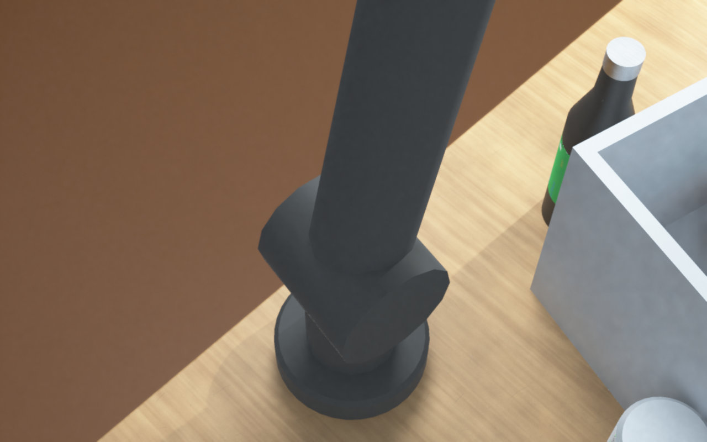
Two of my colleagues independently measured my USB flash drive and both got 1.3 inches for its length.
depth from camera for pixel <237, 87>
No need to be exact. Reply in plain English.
Estimated at 87 inches.
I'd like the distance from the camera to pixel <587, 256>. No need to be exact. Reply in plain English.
I'd say 35 inches.
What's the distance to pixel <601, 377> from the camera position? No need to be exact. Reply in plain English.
Pixel <601, 377> sits about 38 inches away.
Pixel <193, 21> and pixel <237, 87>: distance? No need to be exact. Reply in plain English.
roughly 8 inches
